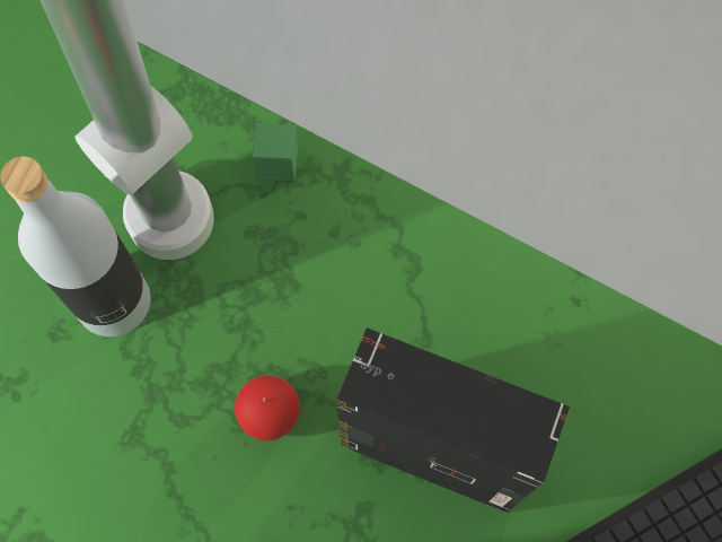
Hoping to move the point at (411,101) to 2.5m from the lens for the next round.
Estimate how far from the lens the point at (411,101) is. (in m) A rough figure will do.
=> 2.17m
